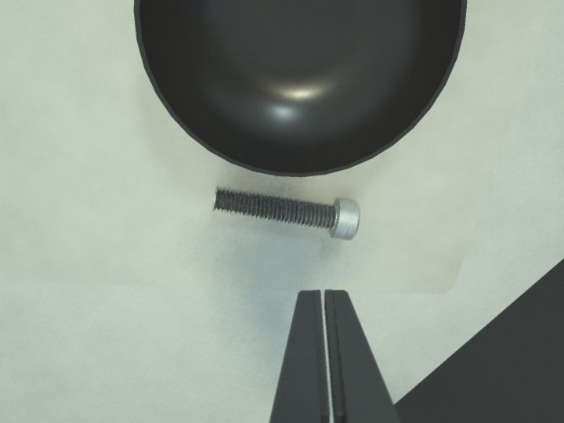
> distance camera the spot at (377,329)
47.5 cm
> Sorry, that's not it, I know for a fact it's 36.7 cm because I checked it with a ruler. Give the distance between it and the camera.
36.7 cm
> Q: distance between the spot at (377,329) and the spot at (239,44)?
23 cm
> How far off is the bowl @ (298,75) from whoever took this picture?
25.4 cm
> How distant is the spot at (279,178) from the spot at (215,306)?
11.5 cm
